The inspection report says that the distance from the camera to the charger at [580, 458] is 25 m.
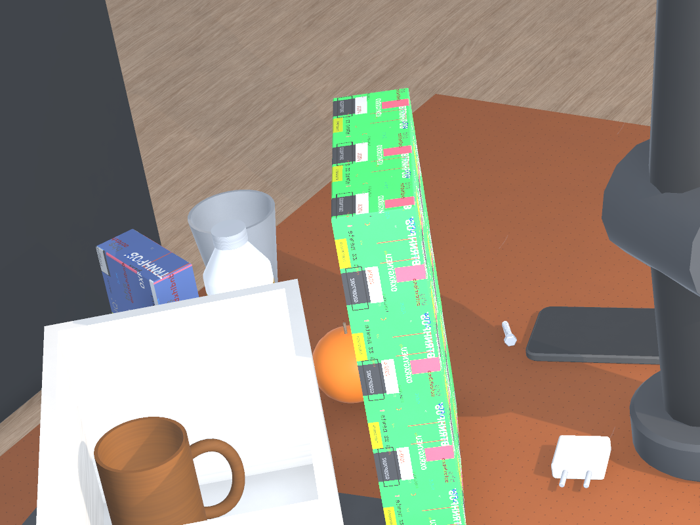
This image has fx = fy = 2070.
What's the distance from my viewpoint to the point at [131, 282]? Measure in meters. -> 1.64 m
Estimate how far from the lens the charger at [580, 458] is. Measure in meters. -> About 1.61 m, going by the photo. Is 25 m a typo?
